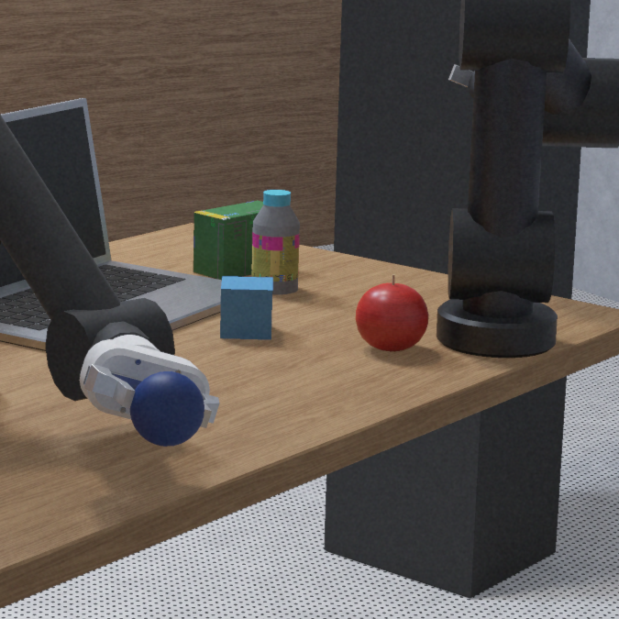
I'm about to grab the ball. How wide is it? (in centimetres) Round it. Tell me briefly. Around 6 centimetres across.
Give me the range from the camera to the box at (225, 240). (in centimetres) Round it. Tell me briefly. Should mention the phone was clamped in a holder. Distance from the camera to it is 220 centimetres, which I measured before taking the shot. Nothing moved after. It's 220 centimetres, as stated.
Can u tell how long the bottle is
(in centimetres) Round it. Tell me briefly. 12 centimetres end to end.
